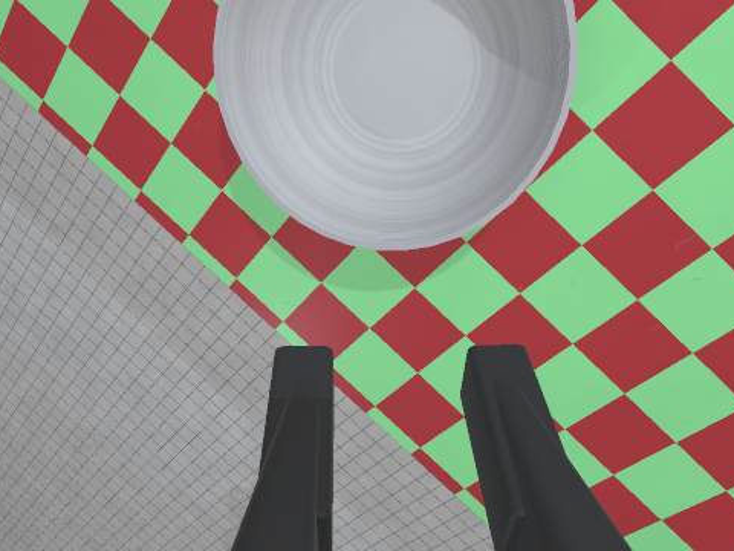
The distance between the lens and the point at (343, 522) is 1324 mm.
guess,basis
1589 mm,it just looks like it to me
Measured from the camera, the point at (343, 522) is 1324 mm away.
